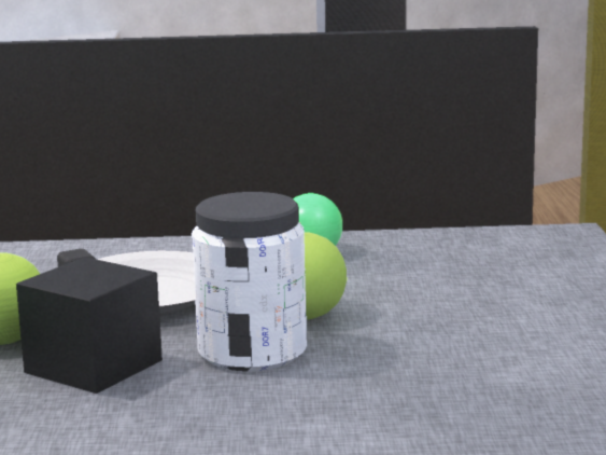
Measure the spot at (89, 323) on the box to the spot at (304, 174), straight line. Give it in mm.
about 744 mm

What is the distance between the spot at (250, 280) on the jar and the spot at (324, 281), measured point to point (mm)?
about 107 mm

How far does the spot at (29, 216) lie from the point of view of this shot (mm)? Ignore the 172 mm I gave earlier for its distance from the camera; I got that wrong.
about 1606 mm

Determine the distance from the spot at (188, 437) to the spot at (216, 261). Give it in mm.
about 137 mm

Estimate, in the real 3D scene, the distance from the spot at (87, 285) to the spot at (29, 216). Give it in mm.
about 720 mm

